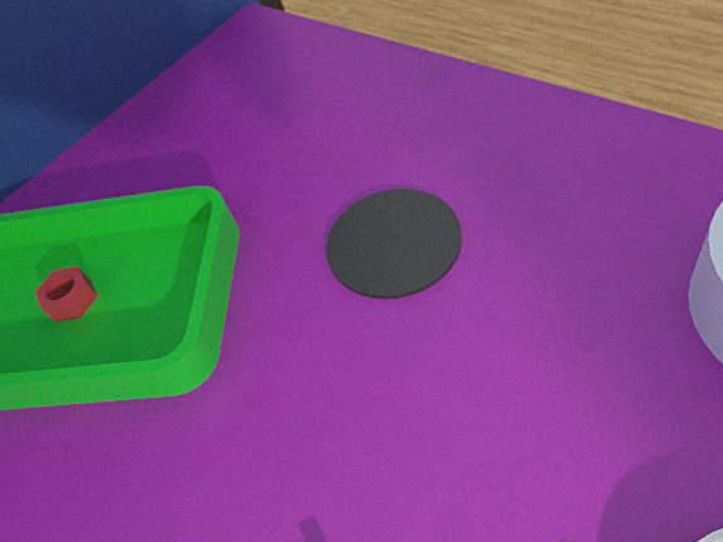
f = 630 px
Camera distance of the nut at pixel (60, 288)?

roughly 43.1cm

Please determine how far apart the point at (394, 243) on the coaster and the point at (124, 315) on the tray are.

roughly 18.5cm

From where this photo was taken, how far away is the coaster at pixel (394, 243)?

roughly 40.3cm

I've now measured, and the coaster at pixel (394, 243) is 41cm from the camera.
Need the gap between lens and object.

41cm

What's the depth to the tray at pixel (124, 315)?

roughly 42.1cm

